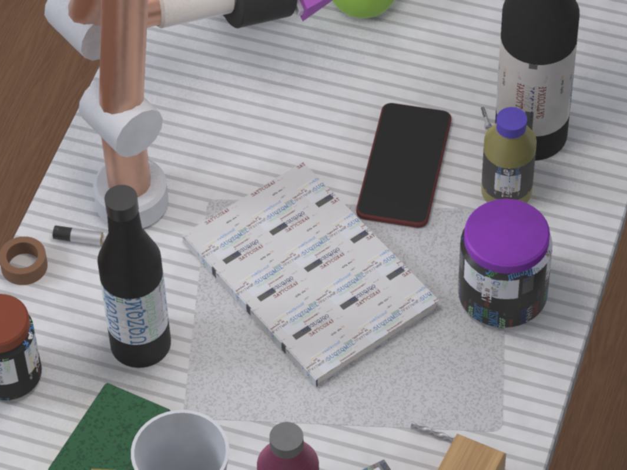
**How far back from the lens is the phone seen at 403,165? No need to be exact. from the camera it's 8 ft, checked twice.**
The stated value is 8 ft.

